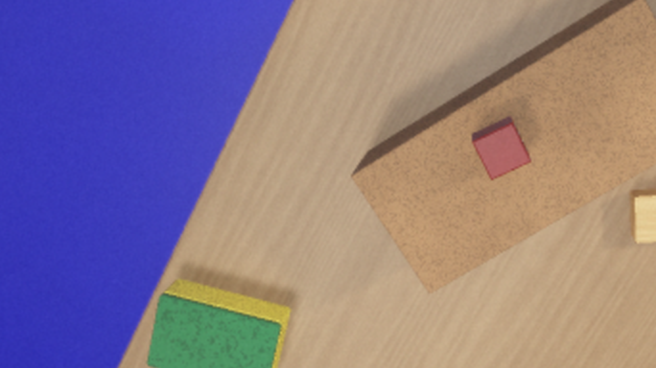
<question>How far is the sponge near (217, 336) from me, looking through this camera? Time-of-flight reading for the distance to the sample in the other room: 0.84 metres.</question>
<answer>The depth is 0.589 metres.</answer>
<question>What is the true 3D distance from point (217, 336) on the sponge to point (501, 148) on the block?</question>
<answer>They're about 0.273 metres apart.</answer>
